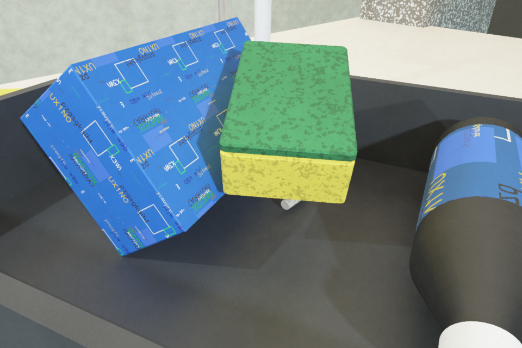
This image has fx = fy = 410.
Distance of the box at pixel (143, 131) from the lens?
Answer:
8.5 inches
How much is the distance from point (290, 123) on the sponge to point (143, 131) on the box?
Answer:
3.1 inches
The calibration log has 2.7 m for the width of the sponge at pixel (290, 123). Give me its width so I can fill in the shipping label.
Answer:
2.7 m can't be right. It looks like about 2.7 inches.
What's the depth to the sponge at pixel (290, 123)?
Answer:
8.5 inches
